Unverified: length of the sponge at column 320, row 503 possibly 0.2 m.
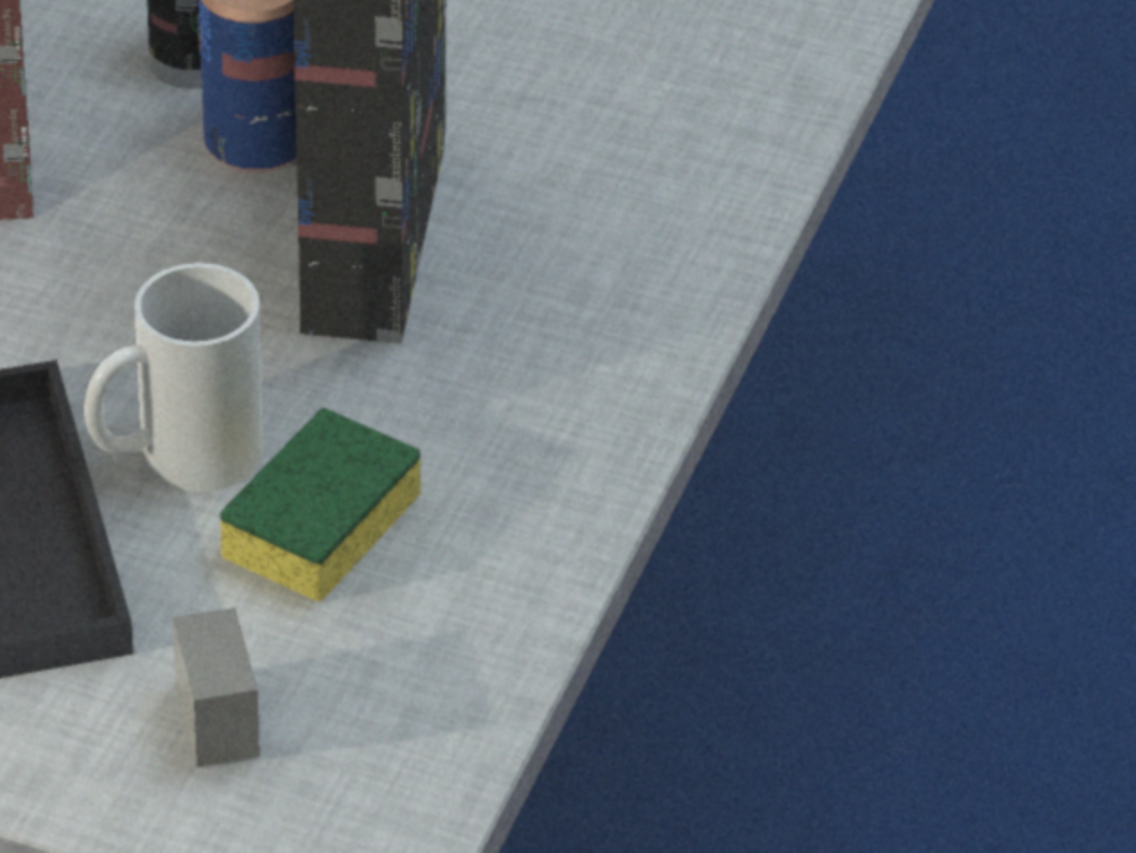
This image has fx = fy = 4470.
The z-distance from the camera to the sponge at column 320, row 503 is 2.4 m.
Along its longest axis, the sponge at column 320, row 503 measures 0.1 m.
